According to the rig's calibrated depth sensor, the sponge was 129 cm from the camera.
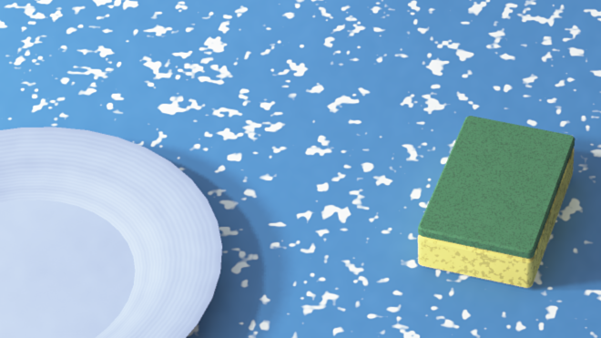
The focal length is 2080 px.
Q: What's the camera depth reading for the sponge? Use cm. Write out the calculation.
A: Depth = 129.0 cm (given)
No estimate is needed, so the answer is 129.0 cm.
